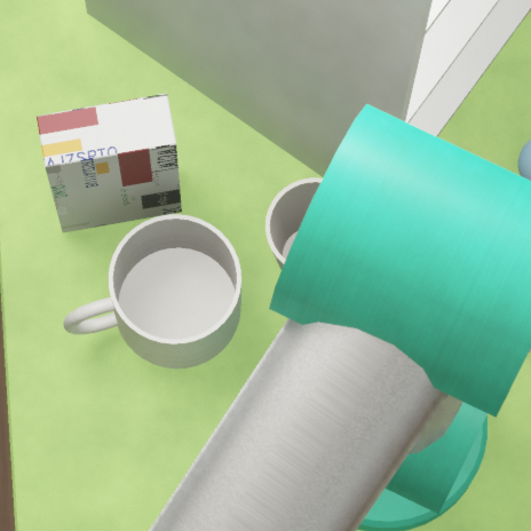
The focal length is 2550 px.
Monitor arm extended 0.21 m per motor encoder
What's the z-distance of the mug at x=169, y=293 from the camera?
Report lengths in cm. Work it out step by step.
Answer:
Actual size ≈ 9.5 cm
Edge pixels: (109, 266), (239, 315)
Size in the image = √((239 − 109)² + (315 − 266)²) = 139 px
Distance from the camera = focal length × actual size / size in the image = 2550 × 9.5 / 139 = 174.3 cm
